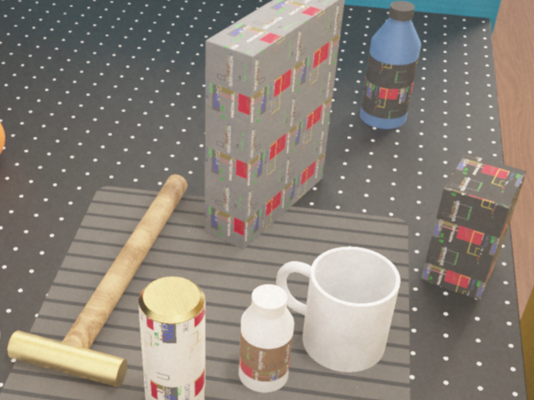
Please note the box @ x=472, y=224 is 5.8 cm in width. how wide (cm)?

5.8 cm

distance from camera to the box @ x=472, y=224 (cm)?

67.9 cm.

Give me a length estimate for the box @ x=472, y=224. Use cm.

11.9 cm.

